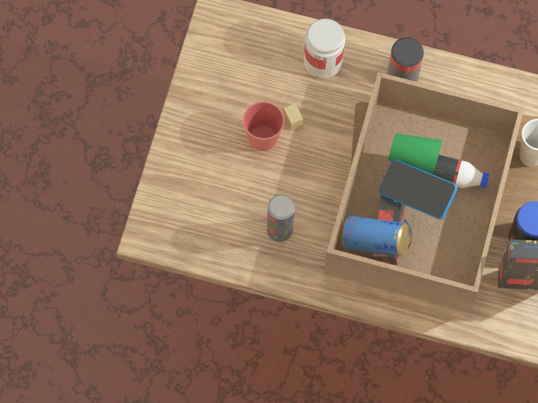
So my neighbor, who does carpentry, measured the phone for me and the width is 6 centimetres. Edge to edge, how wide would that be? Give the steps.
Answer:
True span = 6.0 cm (from the question)
There's nothing to calculate: the width is 6.0 cm.
